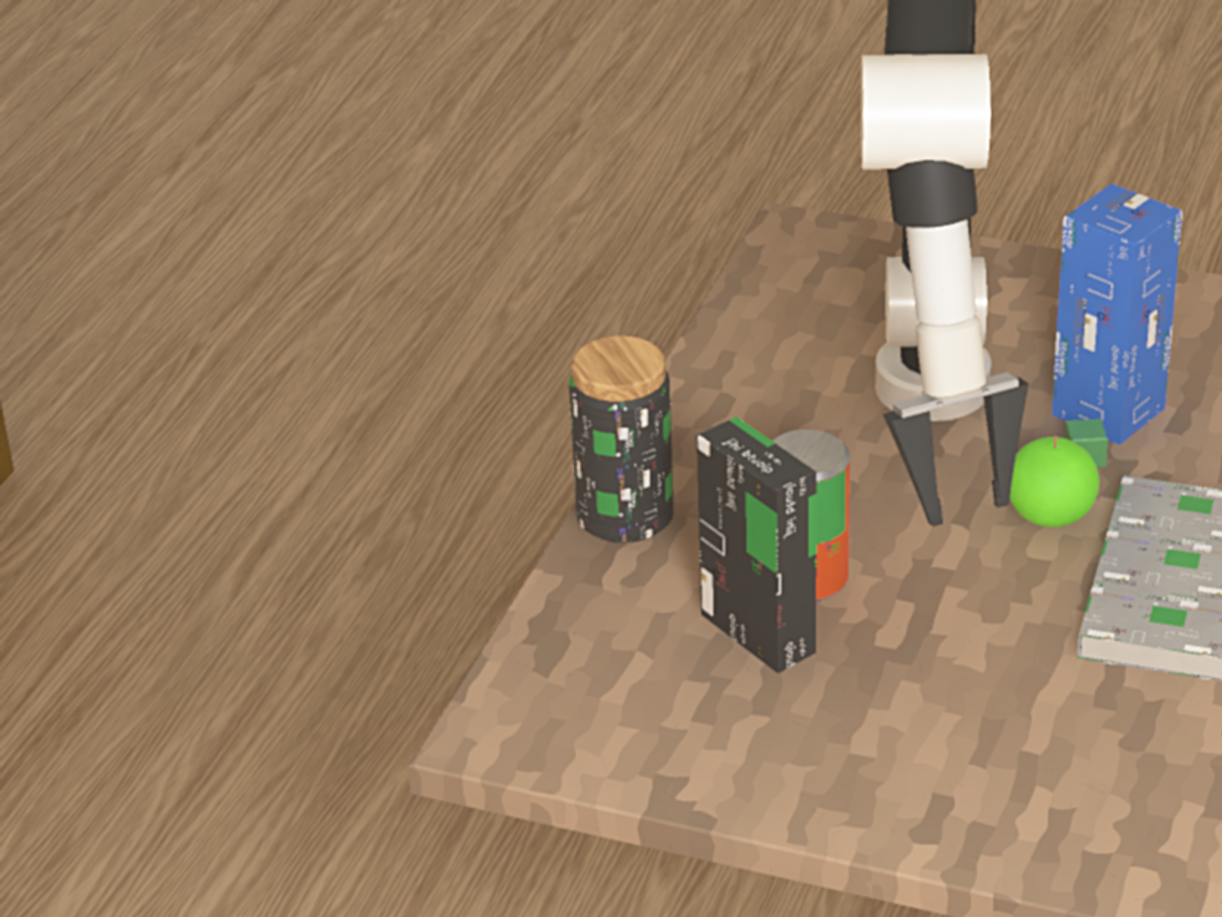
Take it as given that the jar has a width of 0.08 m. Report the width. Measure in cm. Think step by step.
True span ~ 8.0 cm (as stated)
No estimate is needed, so the answer is 8.0 cm.
